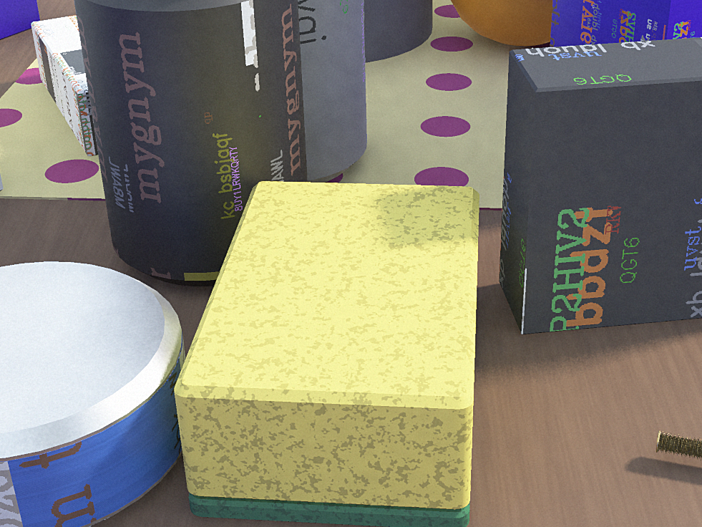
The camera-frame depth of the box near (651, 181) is 0.33 meters.
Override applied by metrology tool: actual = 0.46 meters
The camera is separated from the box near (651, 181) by 0.46 meters.
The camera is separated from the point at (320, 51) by 0.57 meters.
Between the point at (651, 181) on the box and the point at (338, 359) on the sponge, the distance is 0.16 meters.
